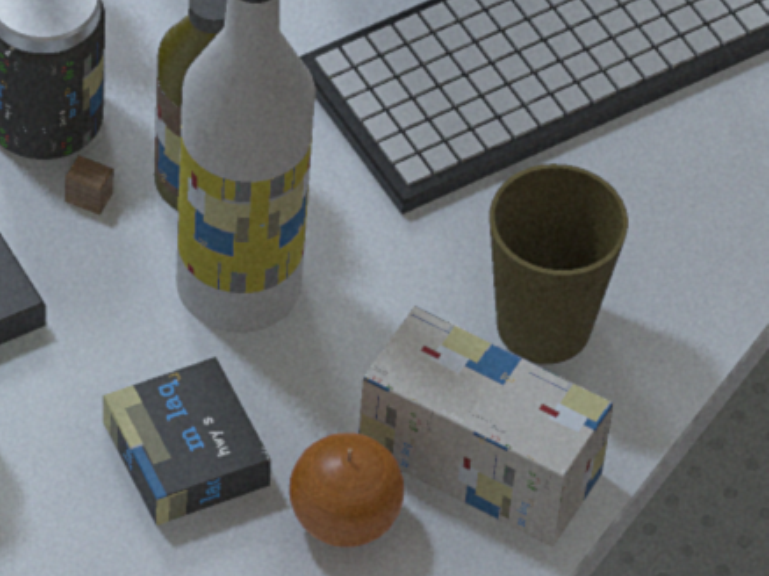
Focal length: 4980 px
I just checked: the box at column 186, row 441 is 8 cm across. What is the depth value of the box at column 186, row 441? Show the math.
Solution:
Real size = 8.0 cm (as stated)
Endpoints: (123, 462), (249, 418)
Size in the image = sqrt((249 - 123)^2 + (462 - 418)^2) = 133 px
Depth = focal length * real size / size in the image = 4980 * 8.0 / 133 = 299.5 cm
